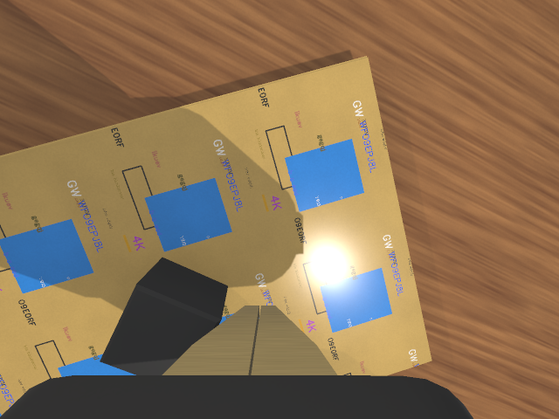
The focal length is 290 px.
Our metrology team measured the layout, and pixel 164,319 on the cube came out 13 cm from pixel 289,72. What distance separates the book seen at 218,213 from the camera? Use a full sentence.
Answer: The camera sees the book seen at 218,213 at a depth of 14.4 cm.
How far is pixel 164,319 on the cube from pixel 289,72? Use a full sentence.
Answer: Pixel 164,319 on the cube and pixel 289,72 are 13 cm apart.
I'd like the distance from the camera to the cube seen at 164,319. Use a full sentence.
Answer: In camera coordinates, the cube seen at 164,319 has a depth of 11.3 cm.
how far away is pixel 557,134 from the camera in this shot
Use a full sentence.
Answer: In camera coordinates, pixel 557,134 has a depth of 17.1 cm.
